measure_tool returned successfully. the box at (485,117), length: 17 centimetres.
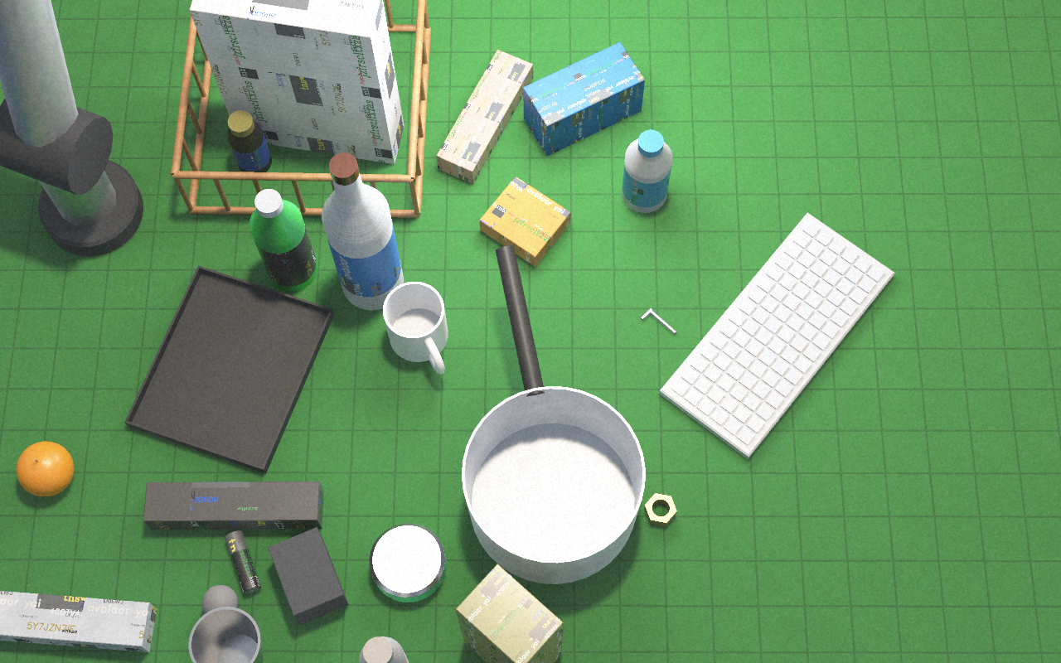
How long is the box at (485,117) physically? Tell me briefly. 17 centimetres.
